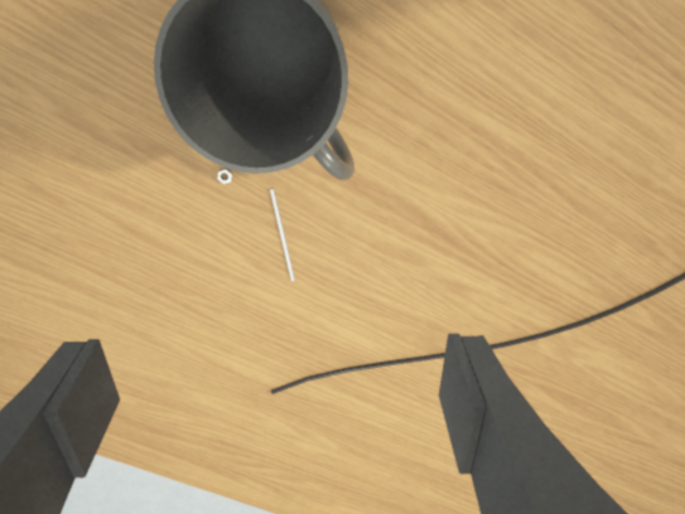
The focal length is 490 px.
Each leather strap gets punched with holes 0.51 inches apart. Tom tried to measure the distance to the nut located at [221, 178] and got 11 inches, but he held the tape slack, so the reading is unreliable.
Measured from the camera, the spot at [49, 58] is 12 inches away.
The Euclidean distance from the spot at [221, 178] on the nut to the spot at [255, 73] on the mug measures 3 inches.
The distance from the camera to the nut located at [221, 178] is 14 inches.
